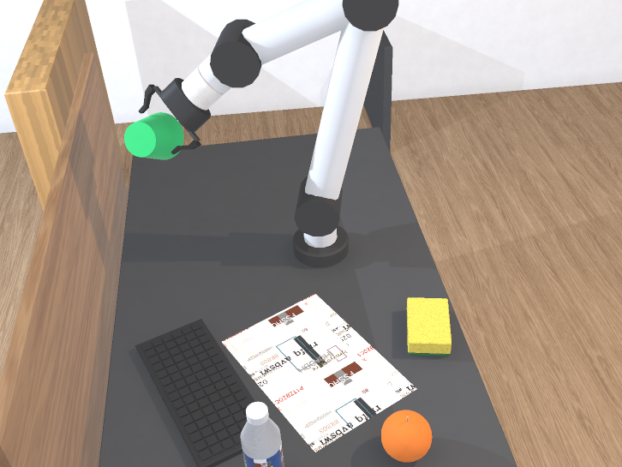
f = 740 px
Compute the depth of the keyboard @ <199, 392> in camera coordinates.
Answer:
It's 123.3 centimetres away.
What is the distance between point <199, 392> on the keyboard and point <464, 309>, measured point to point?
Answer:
~130 centimetres
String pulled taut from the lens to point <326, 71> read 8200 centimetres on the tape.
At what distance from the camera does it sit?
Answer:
8200 centimetres can't be right. It looks like about 332.5 centimetres.
